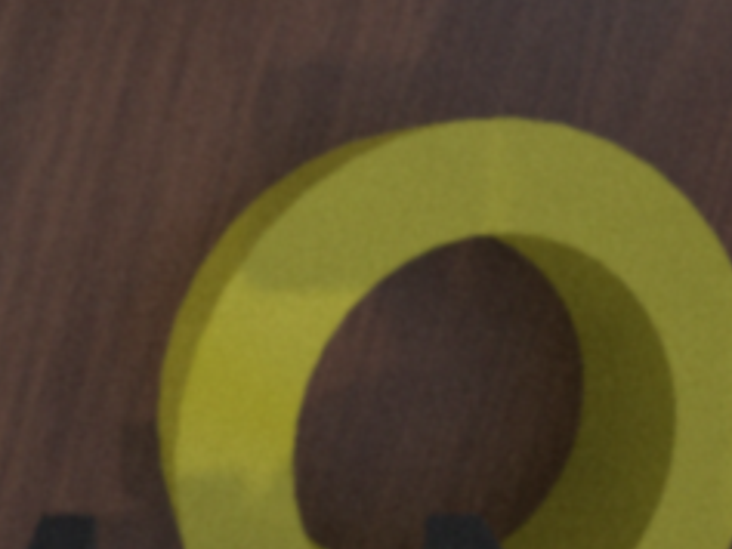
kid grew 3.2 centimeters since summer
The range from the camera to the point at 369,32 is 13.7 centimeters.
